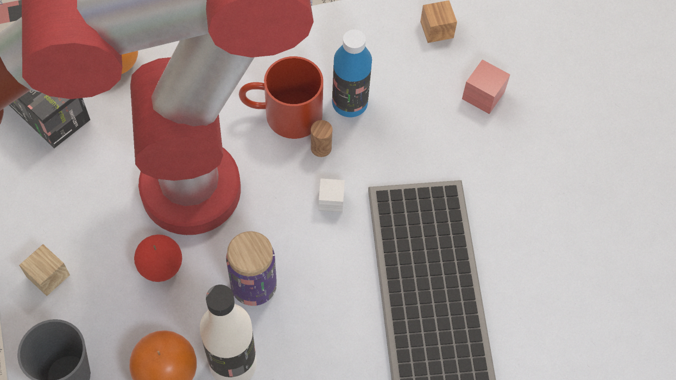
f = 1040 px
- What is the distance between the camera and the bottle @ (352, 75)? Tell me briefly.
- It's roughly 1394 mm from the lens.
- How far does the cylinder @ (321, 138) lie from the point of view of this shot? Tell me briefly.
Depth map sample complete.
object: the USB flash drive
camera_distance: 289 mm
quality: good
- Roughly 1413 mm from the viewpoint.
